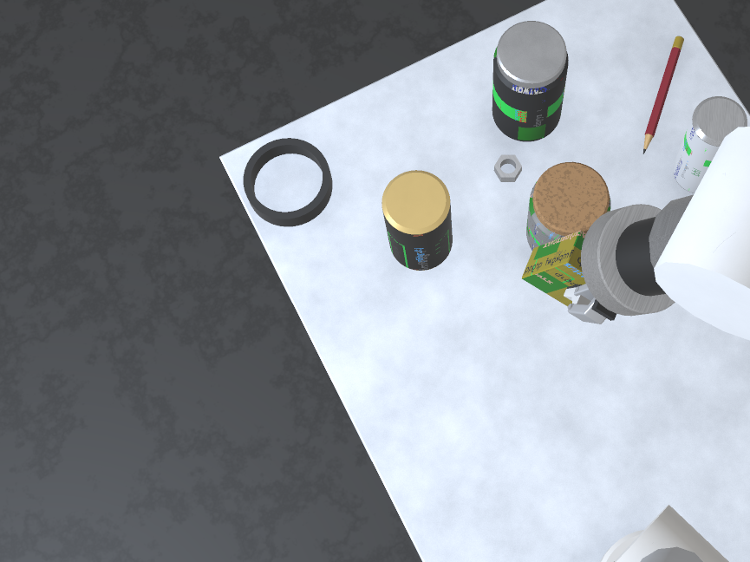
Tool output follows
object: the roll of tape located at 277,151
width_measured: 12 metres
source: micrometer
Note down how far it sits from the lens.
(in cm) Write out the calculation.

12 metres can't be right, so I'll go by the picture.
Real span ≈ 9.0 cm
Edges: (247, 196), (328, 168)
Apparent span = √((328 - 247)² + (196 - 168)²) = 86 px
Focal length ≈ 1260 px
Distance from the camera = focal length · real span / apparent span = 1260 · 9.0 / 86 = 131.9 cm
